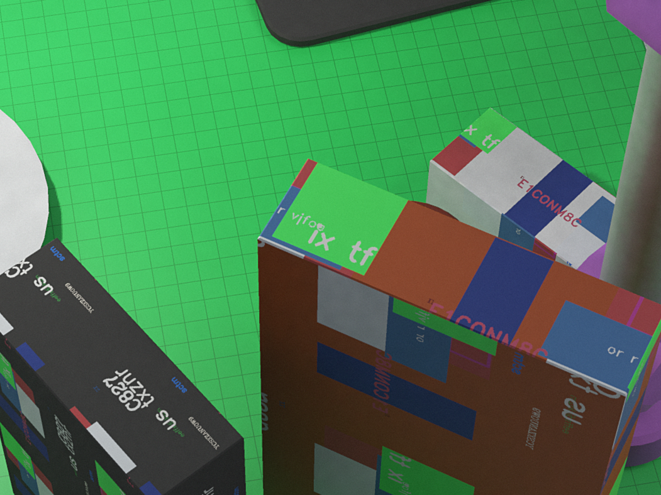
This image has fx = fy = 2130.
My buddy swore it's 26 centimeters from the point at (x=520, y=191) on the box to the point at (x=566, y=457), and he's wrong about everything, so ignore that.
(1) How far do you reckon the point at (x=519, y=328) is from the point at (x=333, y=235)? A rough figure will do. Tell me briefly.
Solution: About 10 centimeters apart.
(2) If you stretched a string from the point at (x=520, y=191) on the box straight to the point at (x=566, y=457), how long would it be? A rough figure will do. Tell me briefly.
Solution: Looks like 31 centimeters.
